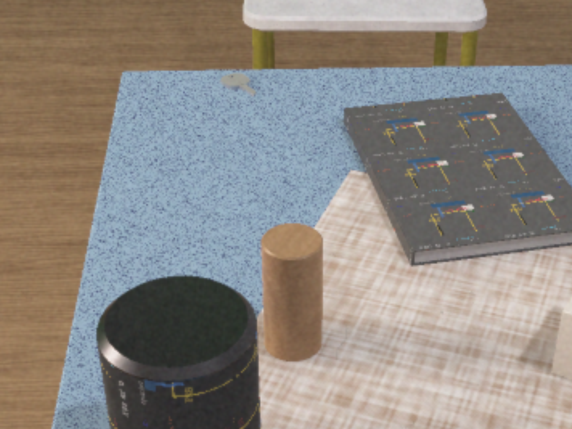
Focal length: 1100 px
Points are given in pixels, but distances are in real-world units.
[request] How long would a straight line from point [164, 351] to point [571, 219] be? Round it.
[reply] 36 cm
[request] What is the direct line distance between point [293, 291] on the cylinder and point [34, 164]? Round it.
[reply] 189 cm
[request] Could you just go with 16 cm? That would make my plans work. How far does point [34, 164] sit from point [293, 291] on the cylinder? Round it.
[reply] 189 cm
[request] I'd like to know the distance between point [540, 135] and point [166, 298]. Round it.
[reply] 44 cm
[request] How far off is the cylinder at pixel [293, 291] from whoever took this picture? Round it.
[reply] 62 cm
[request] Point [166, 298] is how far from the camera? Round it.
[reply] 52 cm
